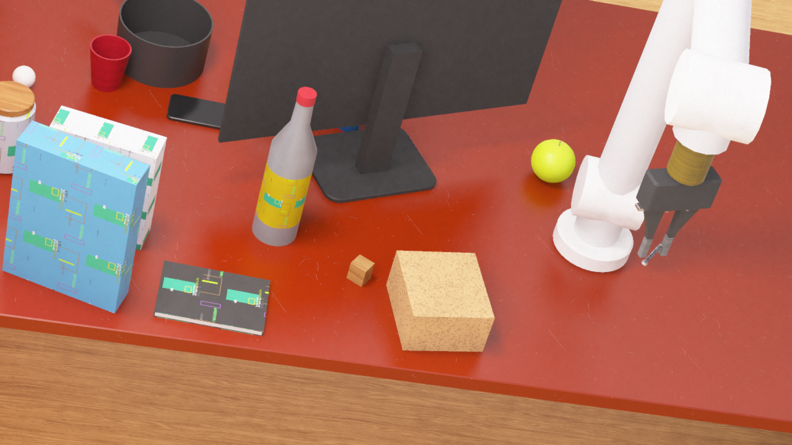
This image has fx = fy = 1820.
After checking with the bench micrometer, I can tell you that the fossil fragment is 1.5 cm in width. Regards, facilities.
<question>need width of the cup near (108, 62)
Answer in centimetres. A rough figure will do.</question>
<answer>~6 cm</answer>
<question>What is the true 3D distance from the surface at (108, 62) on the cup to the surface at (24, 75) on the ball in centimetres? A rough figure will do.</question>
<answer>~15 cm</answer>
